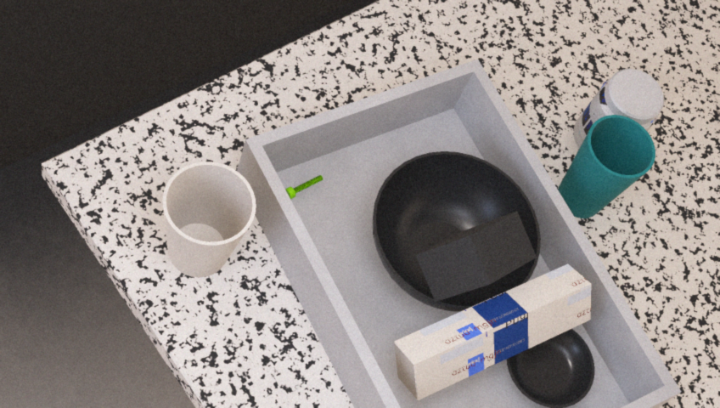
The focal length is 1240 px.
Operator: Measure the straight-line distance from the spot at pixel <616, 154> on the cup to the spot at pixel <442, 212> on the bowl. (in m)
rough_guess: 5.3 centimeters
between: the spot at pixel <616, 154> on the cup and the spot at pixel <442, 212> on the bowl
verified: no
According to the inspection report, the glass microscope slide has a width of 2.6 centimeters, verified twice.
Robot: 0.186 m.
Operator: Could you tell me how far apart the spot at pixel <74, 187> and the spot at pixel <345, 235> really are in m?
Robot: 0.263 m.
